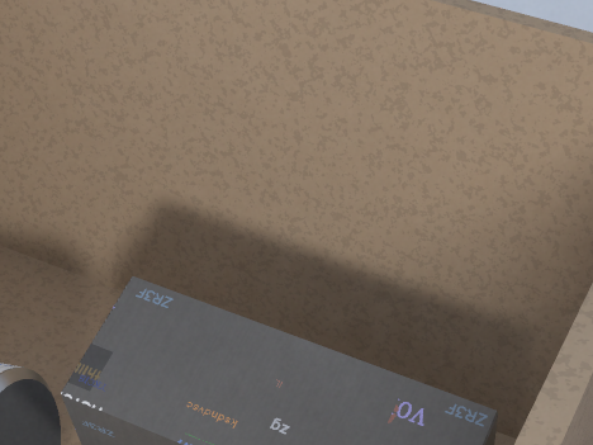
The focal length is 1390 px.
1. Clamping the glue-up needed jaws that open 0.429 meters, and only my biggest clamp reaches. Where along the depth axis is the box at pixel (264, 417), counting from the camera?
It's roughly 0.558 meters from the lens.
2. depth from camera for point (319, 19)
Estimated at 0.634 meters.
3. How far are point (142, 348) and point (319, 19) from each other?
Roughly 0.172 meters.
